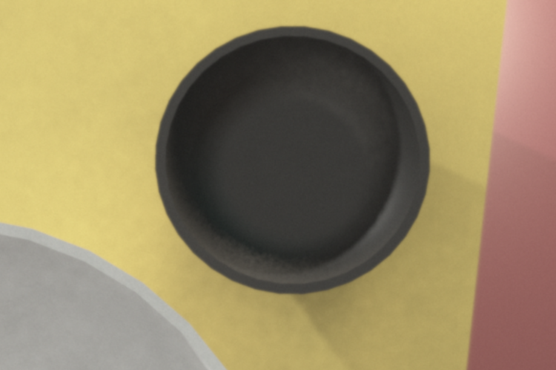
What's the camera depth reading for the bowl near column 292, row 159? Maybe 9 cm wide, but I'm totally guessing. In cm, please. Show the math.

Actual size ≈ 7.7 cm
Edges: (155, 160), (429, 160)
Apparent size = 429 - 155 = 274 px
Focal length ≈ 1700 px
Depth = focal length · actual size / apparent size = 1700 · 7.7 / 274 = 47.8 cm
